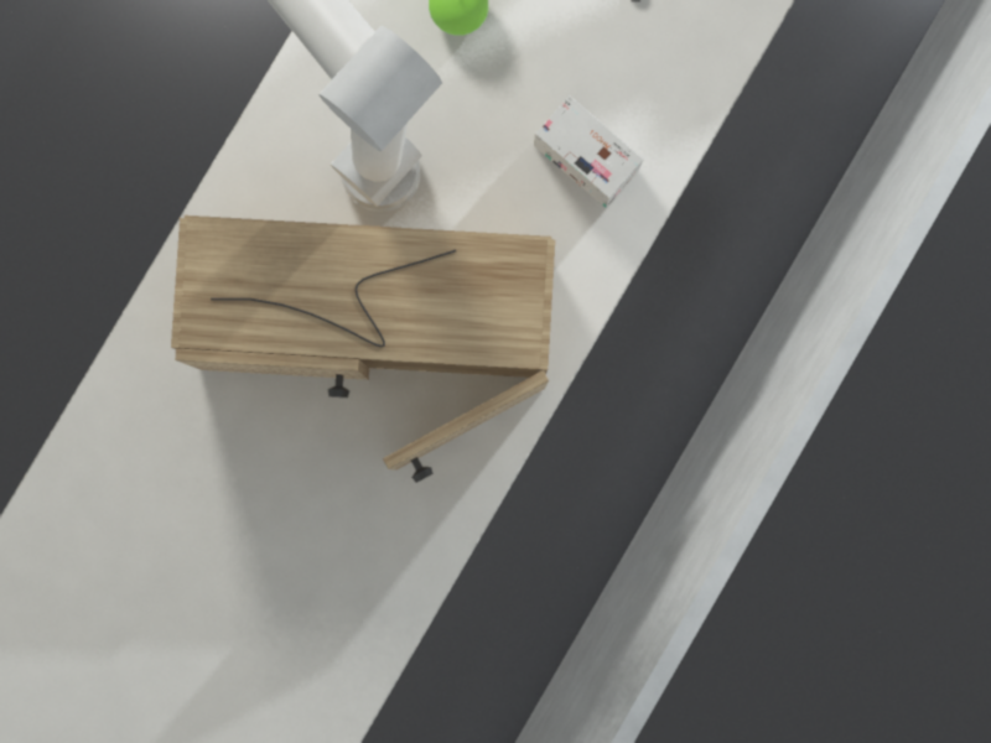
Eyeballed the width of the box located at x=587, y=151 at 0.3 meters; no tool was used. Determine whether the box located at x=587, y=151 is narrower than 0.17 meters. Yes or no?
yes

